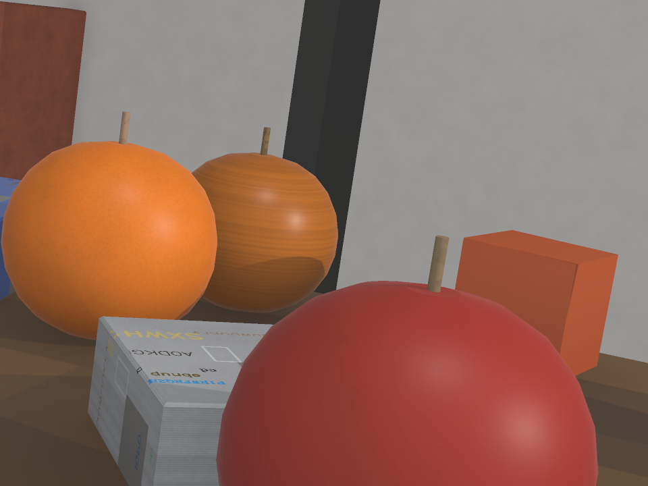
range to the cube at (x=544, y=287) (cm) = 43
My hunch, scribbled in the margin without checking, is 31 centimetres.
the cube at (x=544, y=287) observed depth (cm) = 43
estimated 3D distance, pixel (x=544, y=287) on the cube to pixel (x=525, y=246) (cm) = 2
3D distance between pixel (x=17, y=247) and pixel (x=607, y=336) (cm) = 295
